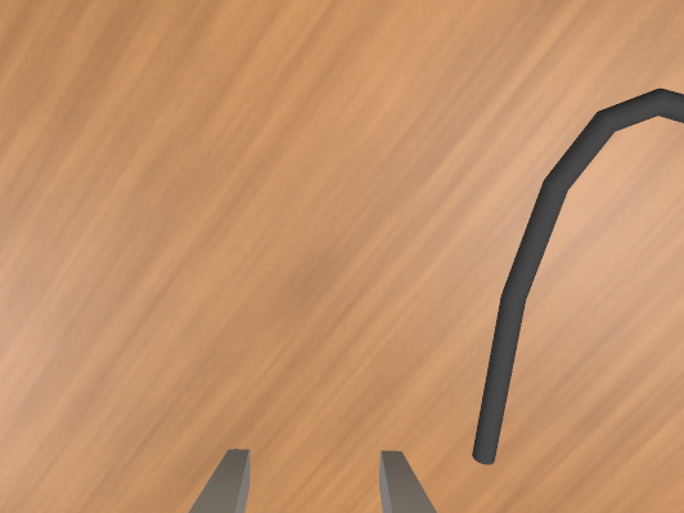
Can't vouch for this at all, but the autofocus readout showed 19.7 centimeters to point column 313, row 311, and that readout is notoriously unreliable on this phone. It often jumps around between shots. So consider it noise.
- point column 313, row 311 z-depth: 13.4 centimeters
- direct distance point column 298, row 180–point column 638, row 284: 8.5 centimeters
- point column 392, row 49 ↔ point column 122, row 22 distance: 5.8 centimeters
